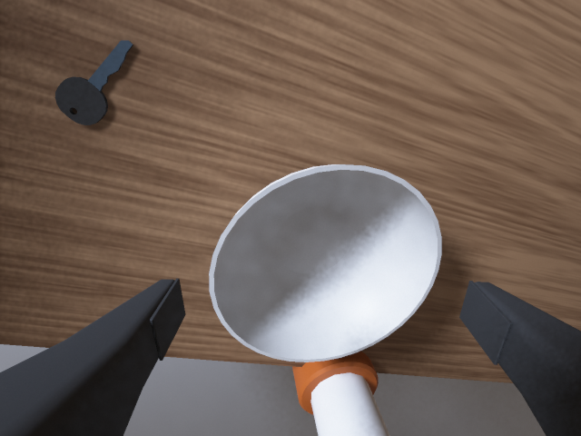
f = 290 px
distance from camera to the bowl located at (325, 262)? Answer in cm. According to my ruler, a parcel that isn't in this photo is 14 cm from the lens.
About 25.6cm from the camera.
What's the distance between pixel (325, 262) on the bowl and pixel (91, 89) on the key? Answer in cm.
Estimated: 20.5cm.
